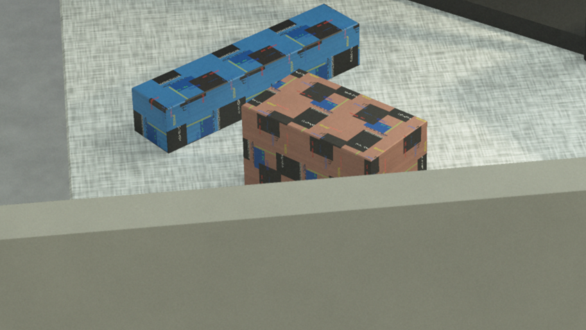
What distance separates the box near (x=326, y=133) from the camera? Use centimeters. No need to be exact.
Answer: approximately 164 cm
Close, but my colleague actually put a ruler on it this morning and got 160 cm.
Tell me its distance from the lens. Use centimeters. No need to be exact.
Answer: 160 cm
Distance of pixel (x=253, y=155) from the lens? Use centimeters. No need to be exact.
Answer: approximately 165 cm
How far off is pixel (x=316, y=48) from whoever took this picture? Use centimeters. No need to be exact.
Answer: approximately 178 cm
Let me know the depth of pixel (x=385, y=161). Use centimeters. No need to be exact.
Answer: approximately 159 cm
